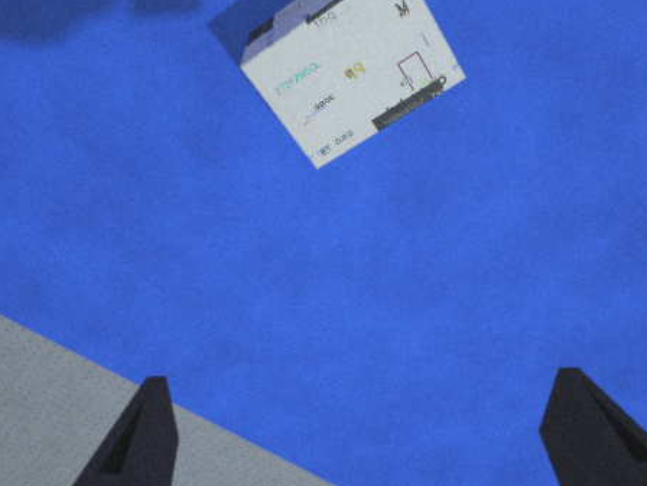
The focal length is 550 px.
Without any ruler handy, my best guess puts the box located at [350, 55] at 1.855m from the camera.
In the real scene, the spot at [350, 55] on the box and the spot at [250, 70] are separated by 0.05m, point to point.
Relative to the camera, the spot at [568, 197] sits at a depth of 0.402m.
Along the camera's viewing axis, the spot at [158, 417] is 0.089m out.
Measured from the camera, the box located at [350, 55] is 0.264m away.
